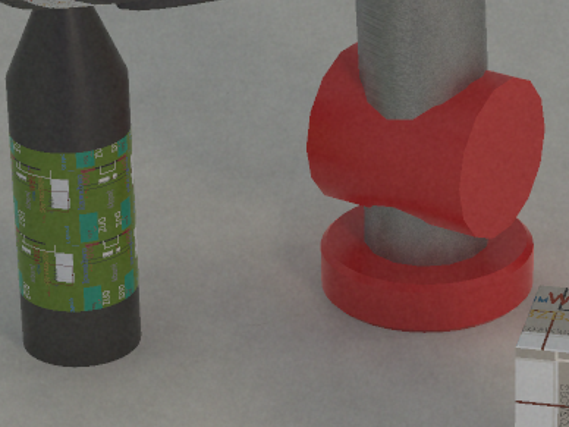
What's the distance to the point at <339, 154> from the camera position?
2.11 m
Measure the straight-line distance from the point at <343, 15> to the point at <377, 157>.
0.51 m
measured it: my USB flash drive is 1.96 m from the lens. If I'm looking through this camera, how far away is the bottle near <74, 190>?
2.04 m
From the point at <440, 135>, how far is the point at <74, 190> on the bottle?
0.23 m
